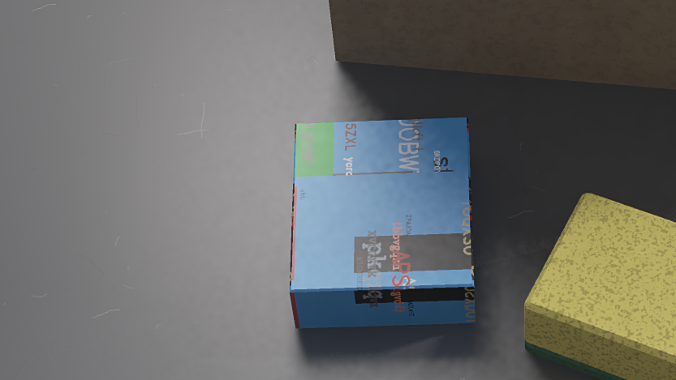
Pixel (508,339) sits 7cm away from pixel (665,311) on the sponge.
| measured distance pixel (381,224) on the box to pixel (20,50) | 21cm |
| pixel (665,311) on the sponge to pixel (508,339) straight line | 7cm |
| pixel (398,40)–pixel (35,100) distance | 17cm |
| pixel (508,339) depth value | 80cm |
